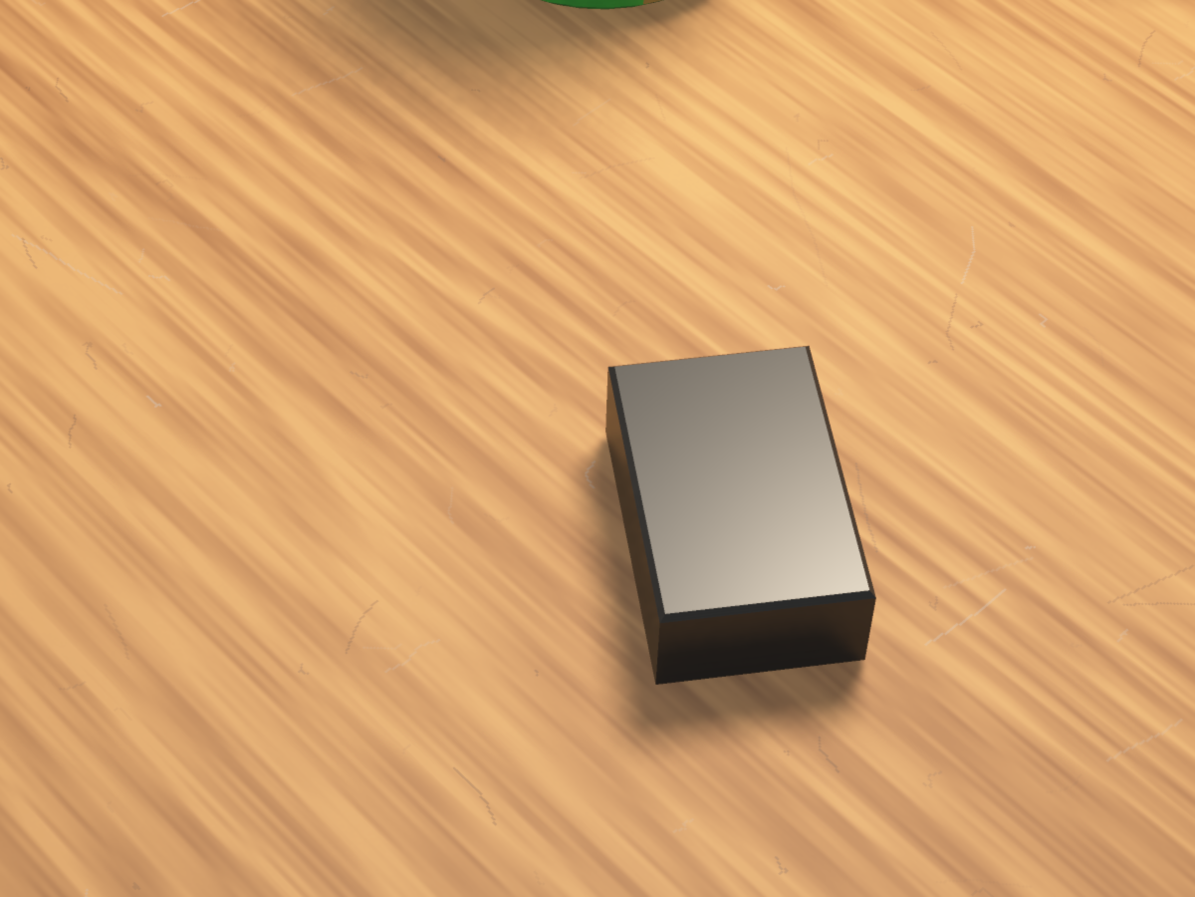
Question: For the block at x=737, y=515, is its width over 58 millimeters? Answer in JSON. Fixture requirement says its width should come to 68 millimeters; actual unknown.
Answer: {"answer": false}

